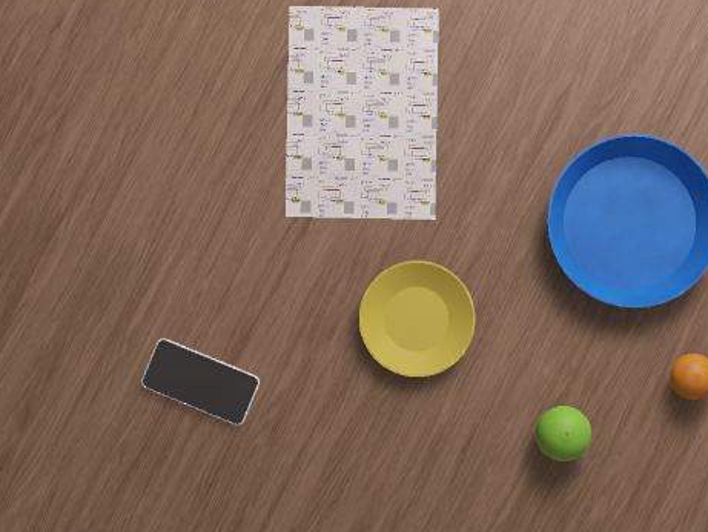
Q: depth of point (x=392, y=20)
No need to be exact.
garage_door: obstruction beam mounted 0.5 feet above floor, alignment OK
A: 9 feet
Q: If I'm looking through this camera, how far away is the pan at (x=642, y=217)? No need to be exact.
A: 9 feet
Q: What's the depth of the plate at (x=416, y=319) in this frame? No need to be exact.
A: 9 feet
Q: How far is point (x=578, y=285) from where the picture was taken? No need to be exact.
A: 9 feet
